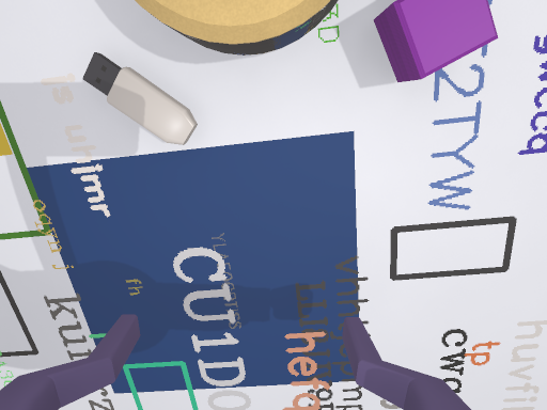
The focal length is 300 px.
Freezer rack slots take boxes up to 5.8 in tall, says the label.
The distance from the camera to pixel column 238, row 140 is 5 in.
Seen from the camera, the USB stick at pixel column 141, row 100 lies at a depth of 5 in.
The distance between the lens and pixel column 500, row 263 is 6 in.
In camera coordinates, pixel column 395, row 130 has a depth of 5 in.
